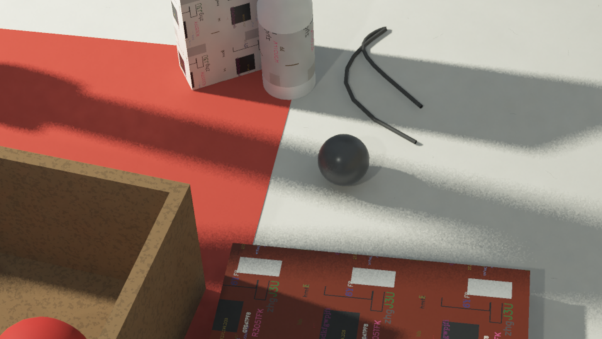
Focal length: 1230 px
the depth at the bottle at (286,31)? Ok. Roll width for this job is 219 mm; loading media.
~1034 mm
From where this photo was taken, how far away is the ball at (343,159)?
~990 mm
